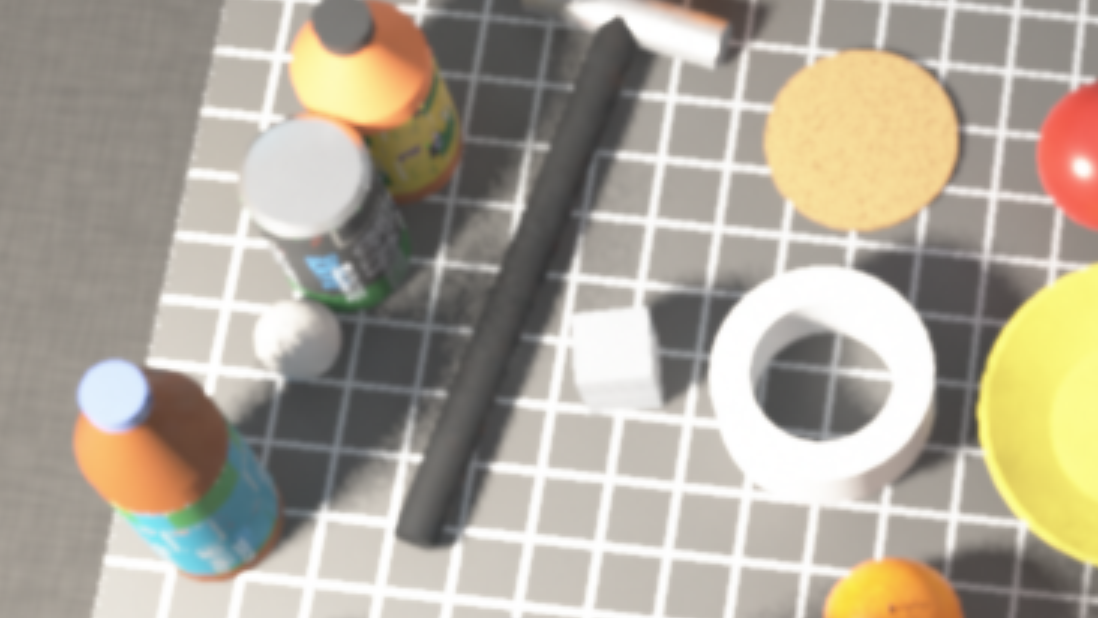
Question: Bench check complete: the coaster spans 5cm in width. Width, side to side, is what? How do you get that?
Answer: Actual size = 5.0 cm (as stated)
Answer: 5.0 cm
